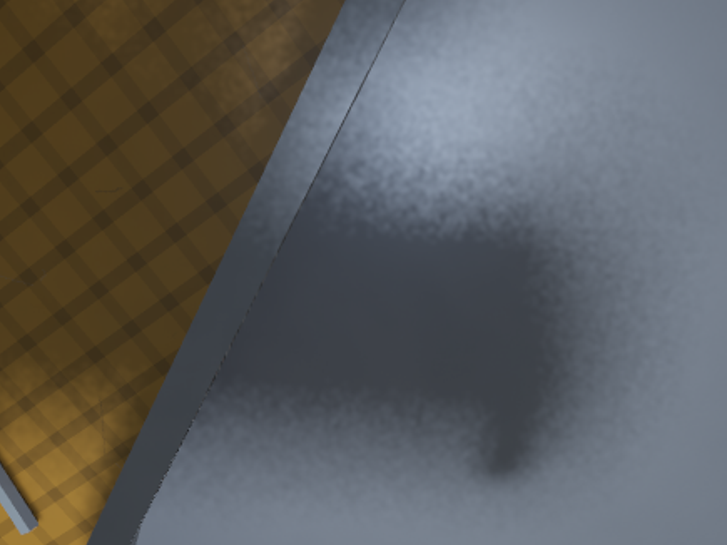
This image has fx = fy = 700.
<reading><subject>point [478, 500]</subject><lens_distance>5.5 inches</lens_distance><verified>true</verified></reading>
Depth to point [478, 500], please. The camera is 5.5 inches from point [478, 500].
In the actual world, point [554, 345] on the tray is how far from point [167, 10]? 3.5 inches
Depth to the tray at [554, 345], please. 5.1 inches.
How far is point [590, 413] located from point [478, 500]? It comes to 1.1 inches.
